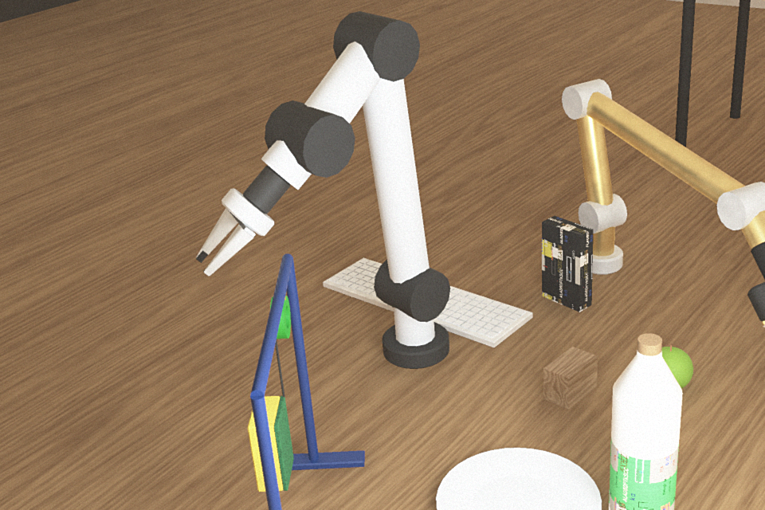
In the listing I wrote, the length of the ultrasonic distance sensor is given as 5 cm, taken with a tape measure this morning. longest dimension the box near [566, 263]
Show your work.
Distance: about 195.9 cm
Edge pixels: (566, 306), (567, 220)
Span in the image = sqrt((567 - 566)^2 + (306 - 220)^2) = 86 px
Focal length: about 1020 px
Actual span = distance * span in the image / focal length = 195.9 * 86 / 1020 = 16.5 cm
